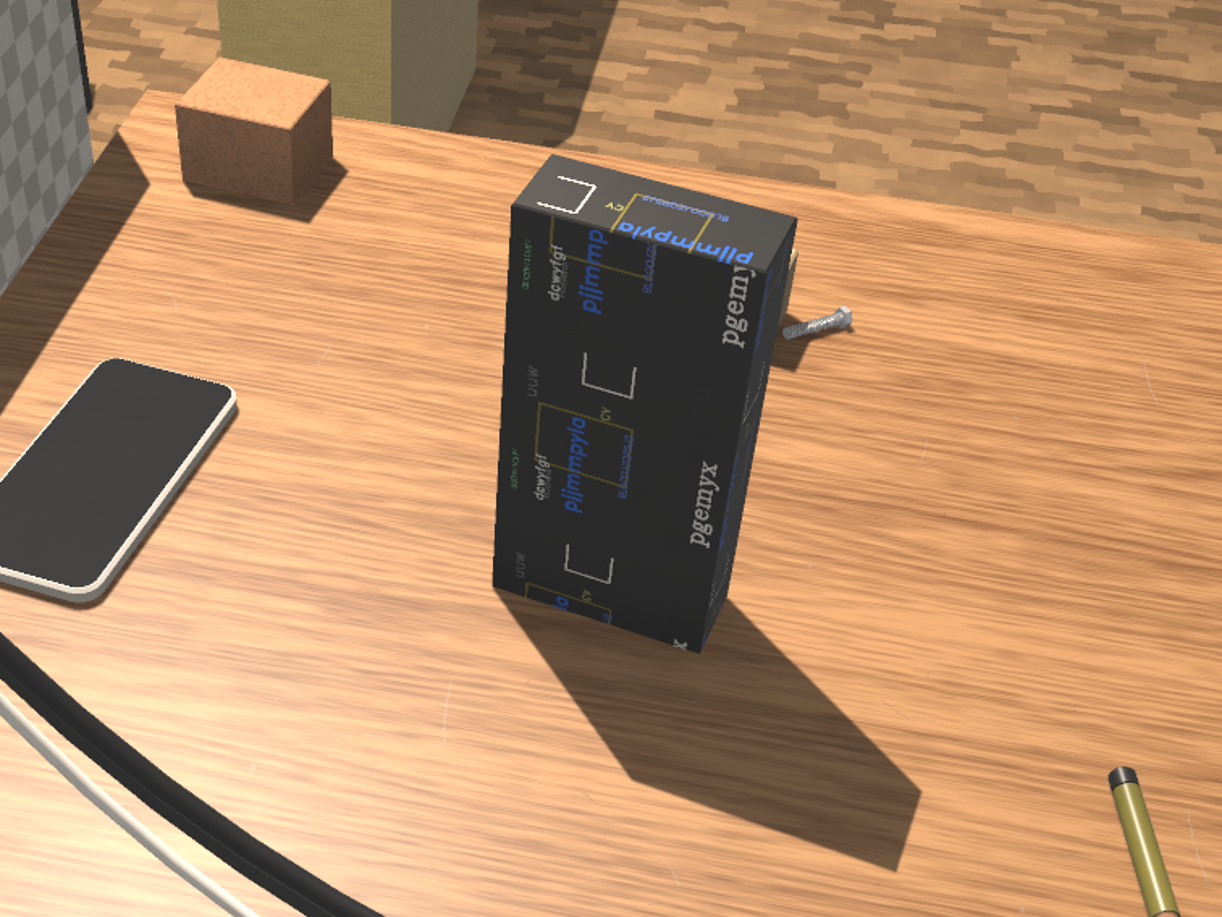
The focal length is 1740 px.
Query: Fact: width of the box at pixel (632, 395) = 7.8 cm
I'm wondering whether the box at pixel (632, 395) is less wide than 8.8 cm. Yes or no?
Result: Yes.
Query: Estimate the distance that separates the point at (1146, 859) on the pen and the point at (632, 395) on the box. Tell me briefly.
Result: Straight line: 20.5 cm.
